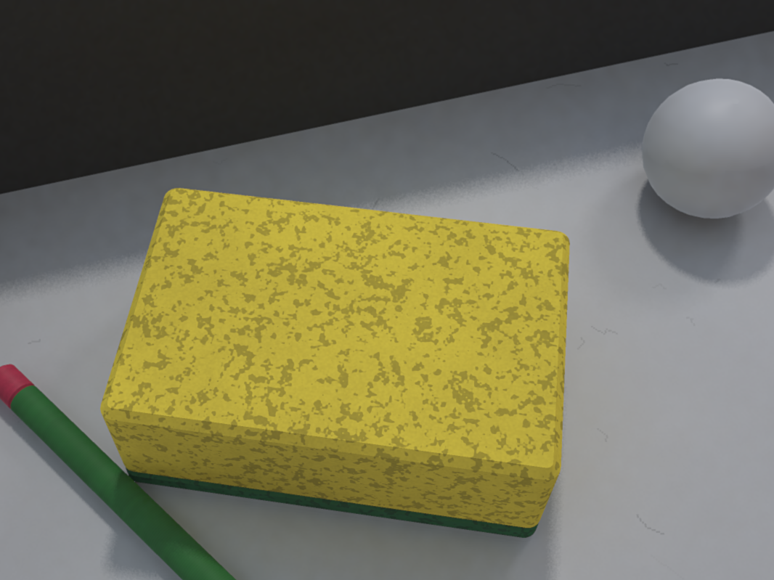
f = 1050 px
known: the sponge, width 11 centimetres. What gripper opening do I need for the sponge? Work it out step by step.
Real span = 11.0 cm, as given
Answer: 11.0 cm
